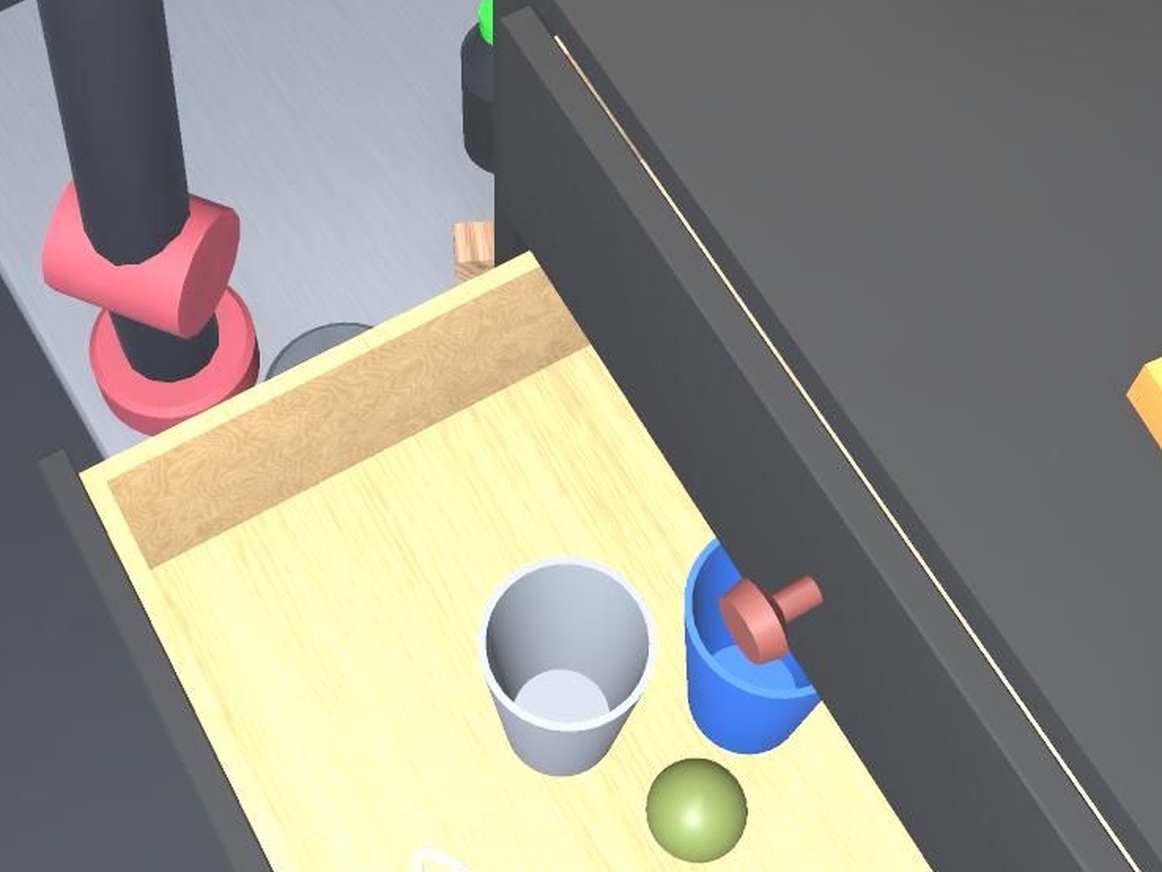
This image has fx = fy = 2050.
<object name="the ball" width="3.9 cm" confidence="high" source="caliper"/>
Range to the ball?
78.8 cm.
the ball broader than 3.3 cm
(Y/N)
Y.
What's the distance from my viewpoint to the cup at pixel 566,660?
84.3 cm.
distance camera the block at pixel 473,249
112.1 cm.
